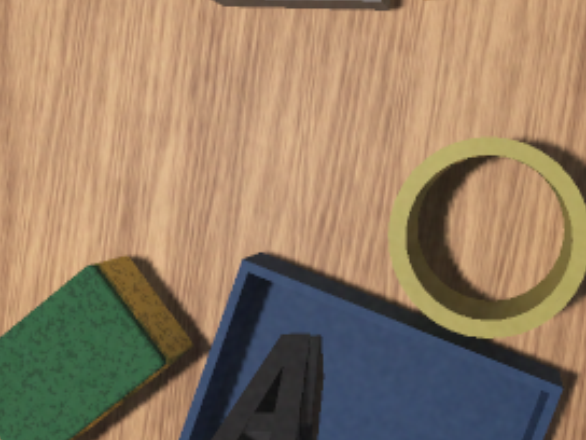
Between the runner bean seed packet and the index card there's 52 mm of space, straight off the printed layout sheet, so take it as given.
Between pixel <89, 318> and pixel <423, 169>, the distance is 188 mm.
